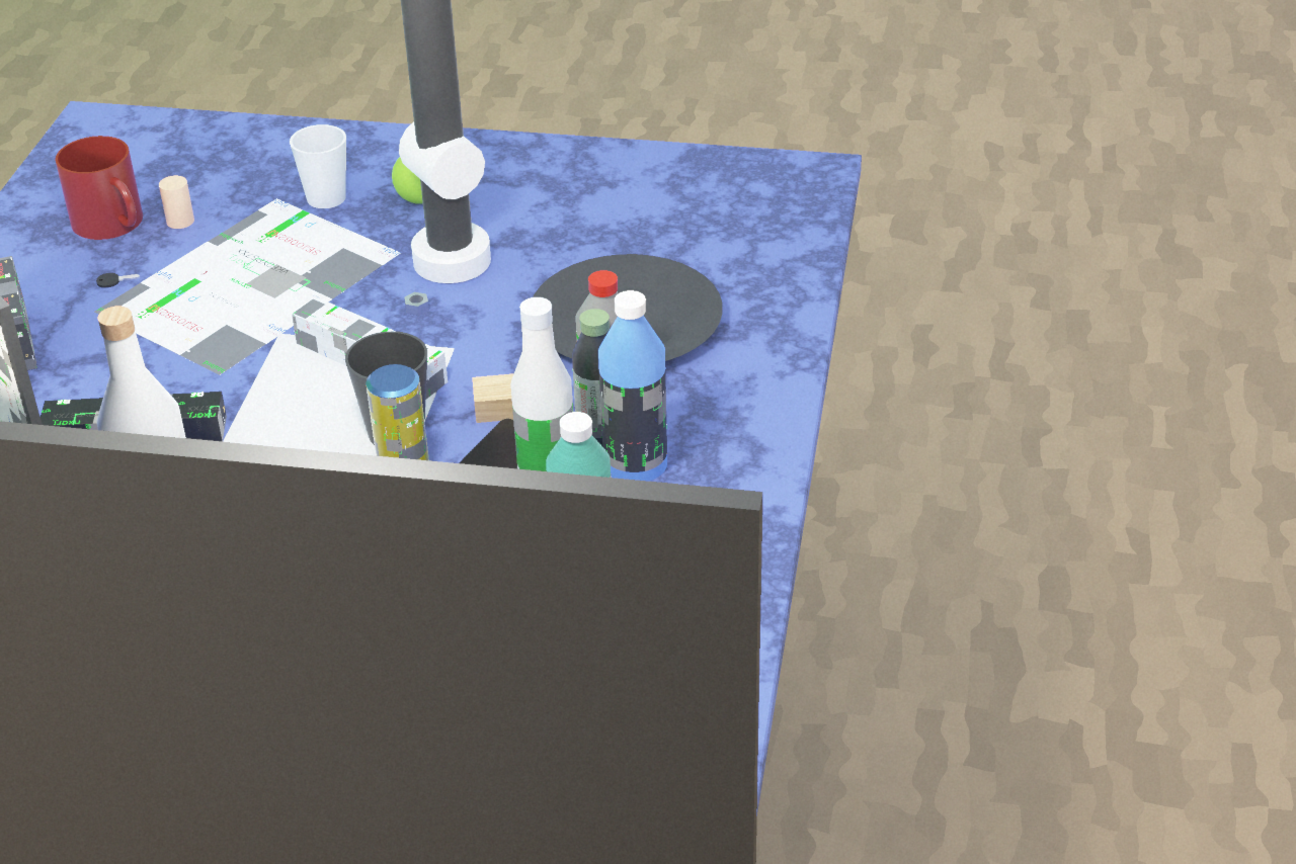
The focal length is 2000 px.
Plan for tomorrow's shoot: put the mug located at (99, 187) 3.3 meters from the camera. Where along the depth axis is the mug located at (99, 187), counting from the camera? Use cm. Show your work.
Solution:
Actual size ~ 13.0 cm
Endpoints: (88, 137), (110, 237)
Size in the image = sqrt((110 - 88)**2 + (237 - 137)**2) = 102 px
Distance = focal length * actual size / size in the image = 2000 * 13.0 / 102 = 254.9 cm
